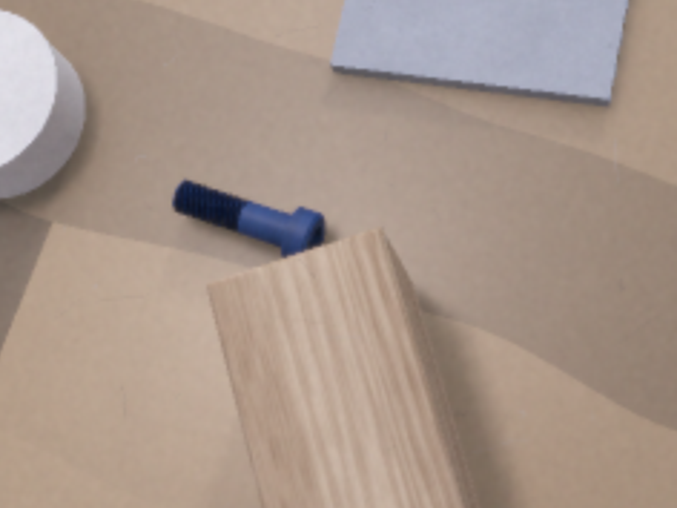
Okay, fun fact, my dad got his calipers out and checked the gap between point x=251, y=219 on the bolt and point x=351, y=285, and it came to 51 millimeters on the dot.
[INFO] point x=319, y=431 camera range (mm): 219
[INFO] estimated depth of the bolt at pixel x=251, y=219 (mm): 270
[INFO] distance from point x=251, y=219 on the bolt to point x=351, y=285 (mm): 51
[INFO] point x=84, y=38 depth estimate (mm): 303
